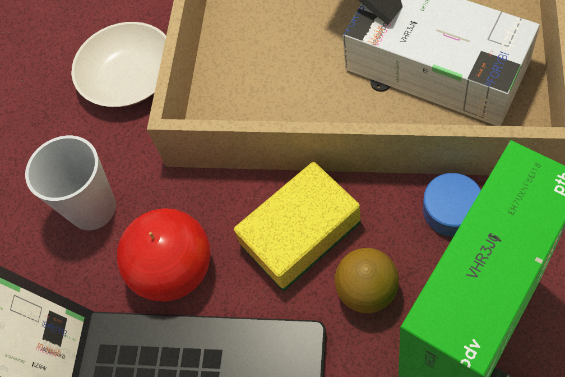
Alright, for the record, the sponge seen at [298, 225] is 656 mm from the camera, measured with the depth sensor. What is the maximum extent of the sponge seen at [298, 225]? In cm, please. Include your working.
Depth = 65.6 cm (your figure)
Edge pixels: (255, 262), (340, 186)
Apparent size = sqrt((340 - 255)**2 + (262 - 186)**2) = 114 px
Focal length ~ 790 px
True size = depth * apparent size / focal length = 65.6 * 114 / 790 = 9.5 cm
